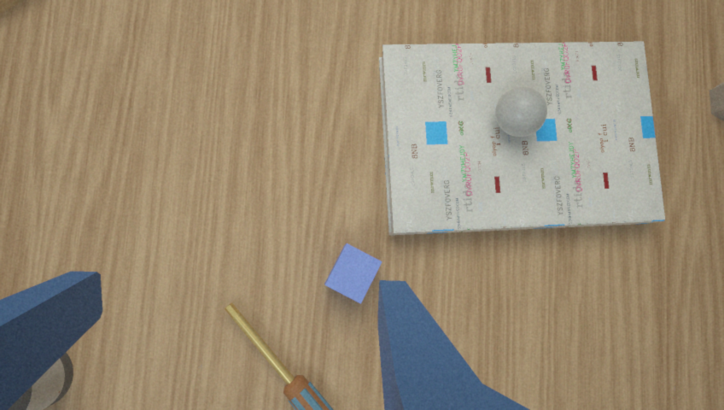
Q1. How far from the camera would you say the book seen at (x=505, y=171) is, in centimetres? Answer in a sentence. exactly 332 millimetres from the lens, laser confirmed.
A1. The answer is 33.2 centimetres.

